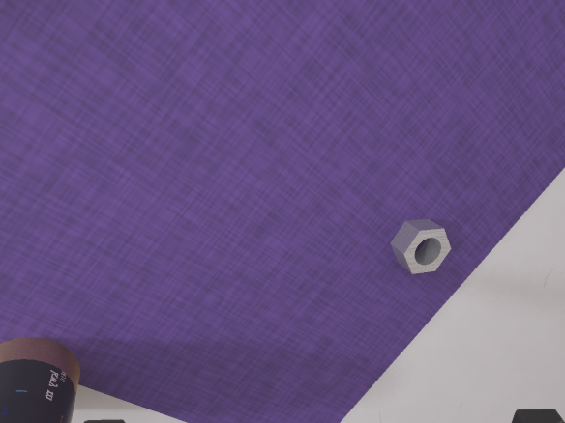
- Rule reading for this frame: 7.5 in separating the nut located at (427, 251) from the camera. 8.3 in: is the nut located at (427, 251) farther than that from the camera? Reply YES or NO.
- NO.
